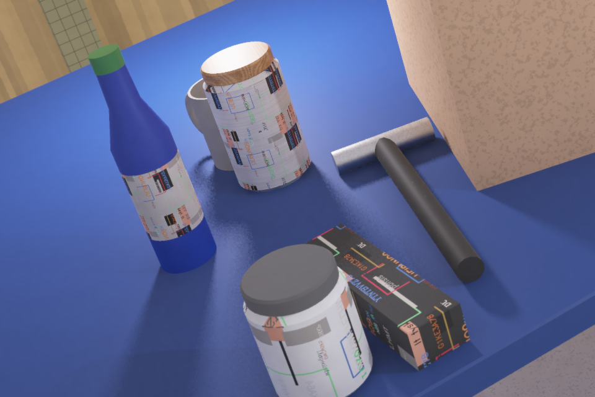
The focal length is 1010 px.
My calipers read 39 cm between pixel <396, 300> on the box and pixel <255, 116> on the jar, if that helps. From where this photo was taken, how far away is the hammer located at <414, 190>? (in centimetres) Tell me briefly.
The camera is 112.4 cm from the hammer located at <414, 190>.
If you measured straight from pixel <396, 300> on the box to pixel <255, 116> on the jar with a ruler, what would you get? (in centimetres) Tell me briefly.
Straight line: 39 cm.
